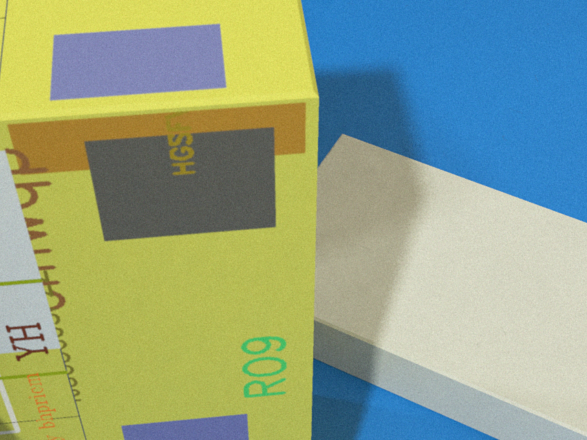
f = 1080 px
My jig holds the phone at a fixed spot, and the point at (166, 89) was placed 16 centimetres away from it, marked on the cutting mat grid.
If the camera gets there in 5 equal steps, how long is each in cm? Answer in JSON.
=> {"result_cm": 3.2}
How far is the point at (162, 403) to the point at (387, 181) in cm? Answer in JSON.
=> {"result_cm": 17}
